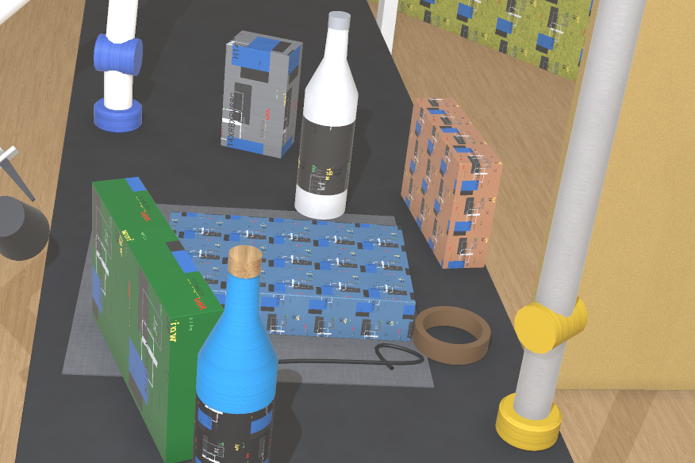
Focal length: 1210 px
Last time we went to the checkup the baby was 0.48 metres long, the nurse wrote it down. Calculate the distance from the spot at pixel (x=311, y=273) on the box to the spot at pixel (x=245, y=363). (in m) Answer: 0.43 metres.
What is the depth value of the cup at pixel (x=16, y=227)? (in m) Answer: 1.458 metres.
